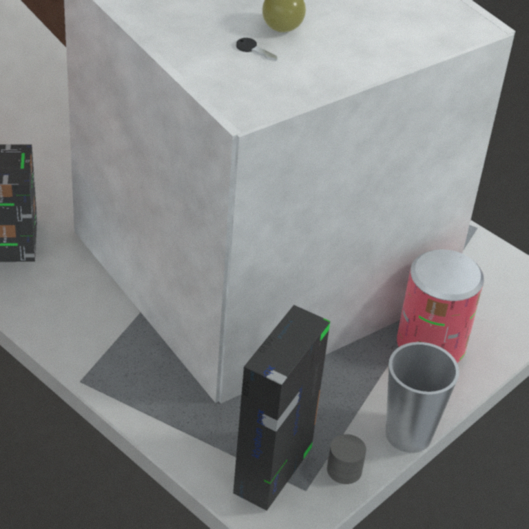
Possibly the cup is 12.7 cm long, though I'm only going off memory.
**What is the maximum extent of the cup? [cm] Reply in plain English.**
The longest visible dimension of the cup is 11.1 cm.

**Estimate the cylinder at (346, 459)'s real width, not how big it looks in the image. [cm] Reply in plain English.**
The physical width of the cylinder at (346, 459) comes out to 3.4 cm.

